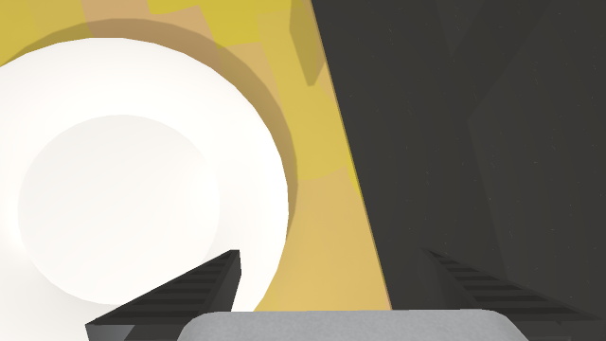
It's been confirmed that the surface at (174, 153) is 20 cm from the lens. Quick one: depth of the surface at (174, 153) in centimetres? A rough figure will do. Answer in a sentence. That's 20 cm.
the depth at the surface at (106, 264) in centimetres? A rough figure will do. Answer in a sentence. The camera is 19 cm from the surface at (106, 264).
